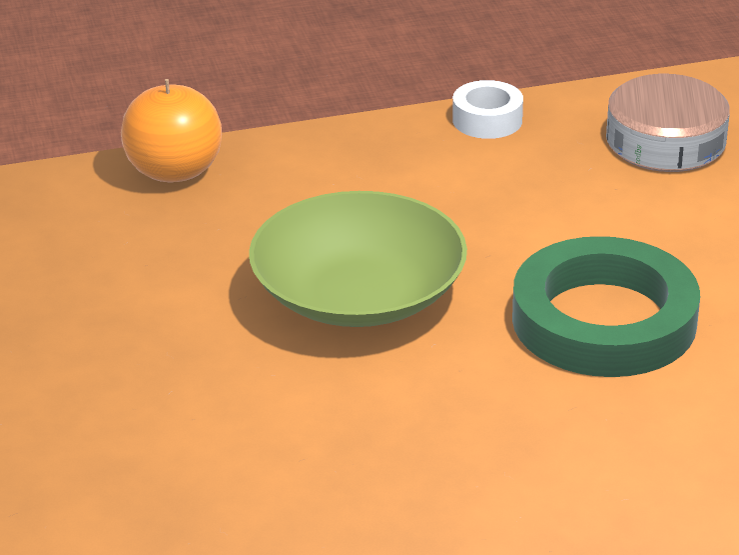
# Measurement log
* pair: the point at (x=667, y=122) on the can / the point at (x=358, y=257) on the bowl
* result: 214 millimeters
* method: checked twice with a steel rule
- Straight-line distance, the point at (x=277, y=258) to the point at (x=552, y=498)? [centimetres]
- 23.3cm.
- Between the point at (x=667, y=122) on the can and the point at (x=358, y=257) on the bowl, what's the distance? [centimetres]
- 21.4cm.
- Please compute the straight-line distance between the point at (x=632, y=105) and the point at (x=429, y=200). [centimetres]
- 14.1cm.
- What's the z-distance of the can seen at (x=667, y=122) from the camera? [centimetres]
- 114.4cm.
